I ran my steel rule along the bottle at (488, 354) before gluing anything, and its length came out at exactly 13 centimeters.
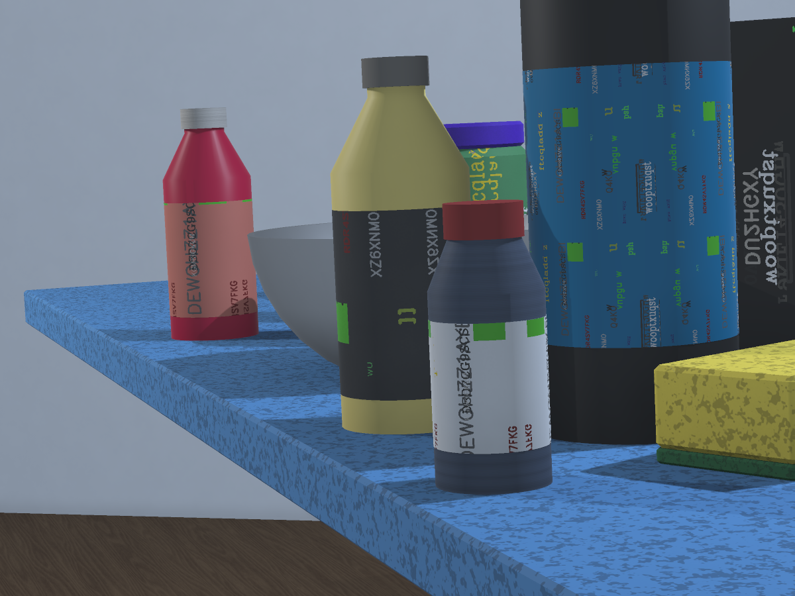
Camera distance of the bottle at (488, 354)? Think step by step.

Real size = 13.0 cm (given)
Opposite edges: (482, 201), (494, 494)
Size in the image = sqrt((494 - 482)**2 + (494 - 201)**2) = 293 px
Focal length ~ 1940 px
Distance from the camera = focal length * real size / size in the image = 1940 * 13.0 / 293 = 86.1 cm
